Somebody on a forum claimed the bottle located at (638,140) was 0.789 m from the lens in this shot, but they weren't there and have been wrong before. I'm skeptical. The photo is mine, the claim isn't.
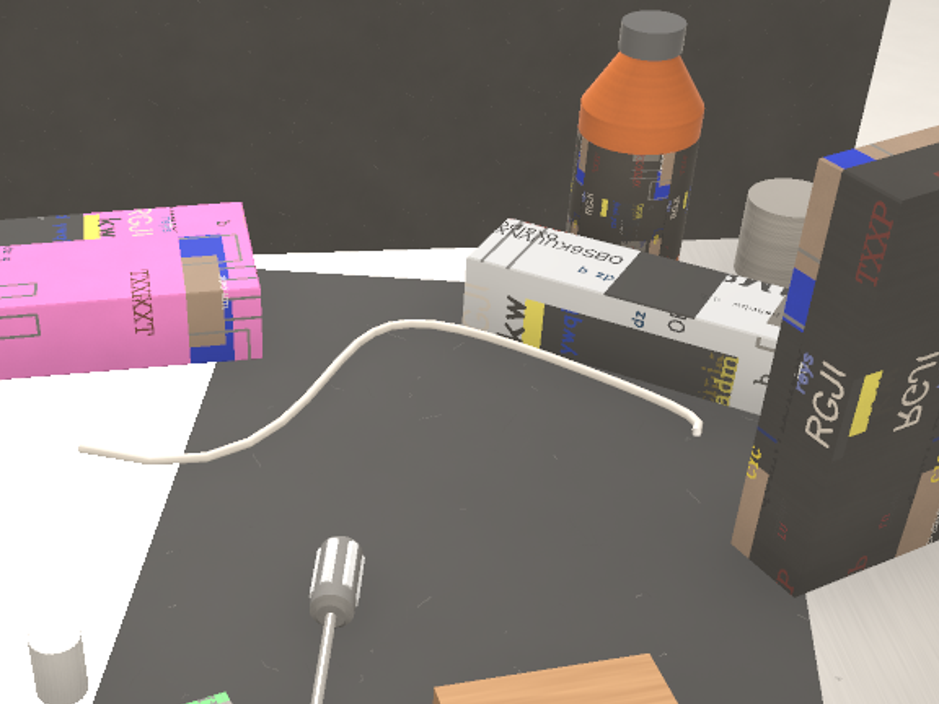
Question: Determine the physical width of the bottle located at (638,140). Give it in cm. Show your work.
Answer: Distance from the camera ≈ 71.1 cm
Edge pixels: (579, 120), (698, 140)
Apparent size = √((698 − 579)² + (140 − 120)²) = 121 px
Focal length ≈ 1470 px
Physical size = distance from the camera × apparent size / focal length = 71.1 × 121 / 1470 = 5.9 cm
